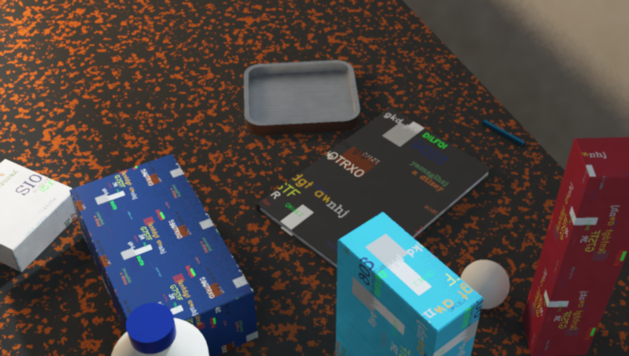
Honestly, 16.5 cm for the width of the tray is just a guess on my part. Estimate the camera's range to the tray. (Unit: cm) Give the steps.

True size: about 11.6 cm
Edges: (244, 100), (357, 94)
Size in the image = sqrt((357 - 244)^2 + (100 - 94)^2) = 113 px
Focal length: about 840 px
Distance from the camera = focal length * true size / size in the image = 840 * 11.6 / 113 = 86.2 cm
